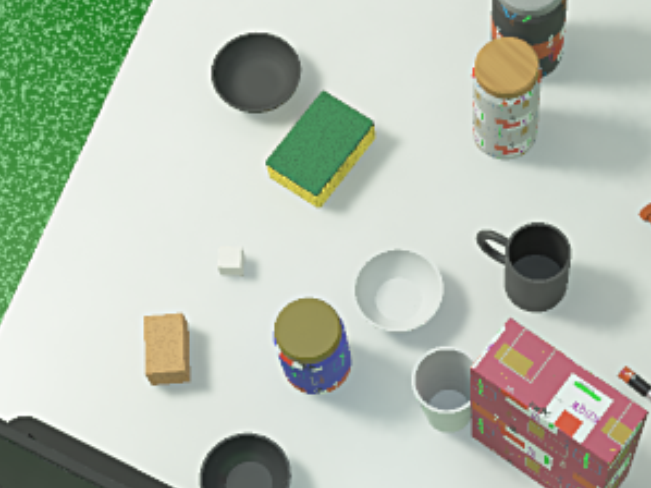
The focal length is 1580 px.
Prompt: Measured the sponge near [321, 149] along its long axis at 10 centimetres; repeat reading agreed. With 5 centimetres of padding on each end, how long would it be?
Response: Going by the figure you gave, it's 20 centimetres.

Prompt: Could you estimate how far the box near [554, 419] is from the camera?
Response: The camera is 126 centimetres from the box near [554, 419].

